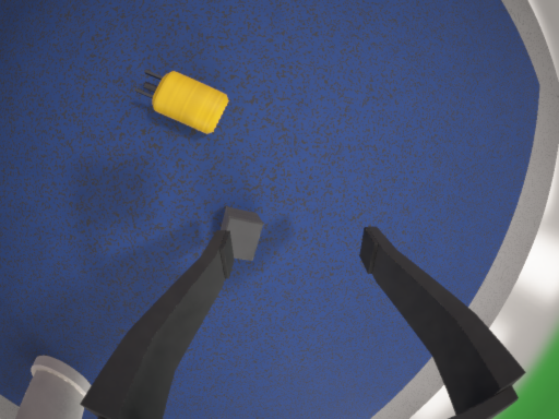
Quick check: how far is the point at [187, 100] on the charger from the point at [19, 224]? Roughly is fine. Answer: 19 centimeters.
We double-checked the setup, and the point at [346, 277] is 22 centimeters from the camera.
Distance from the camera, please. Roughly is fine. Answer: 22 centimeters.
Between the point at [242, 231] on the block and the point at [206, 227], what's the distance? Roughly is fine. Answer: 3 centimeters.
